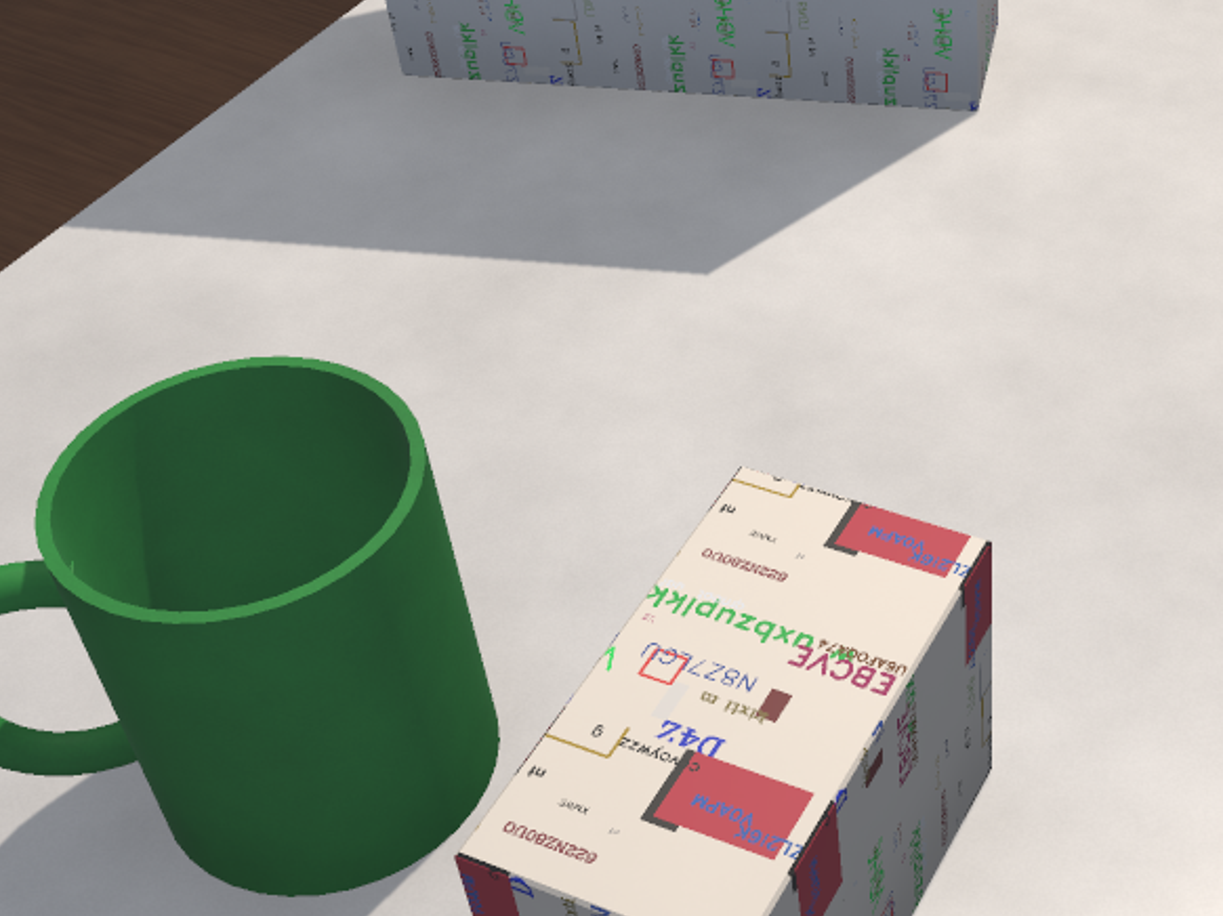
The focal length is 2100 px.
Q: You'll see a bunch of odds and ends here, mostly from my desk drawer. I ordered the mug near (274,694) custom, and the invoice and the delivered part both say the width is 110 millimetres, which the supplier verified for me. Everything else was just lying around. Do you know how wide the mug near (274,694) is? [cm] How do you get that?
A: Physical span = 11.0 cm (given)
So the width is 11.0 cm.
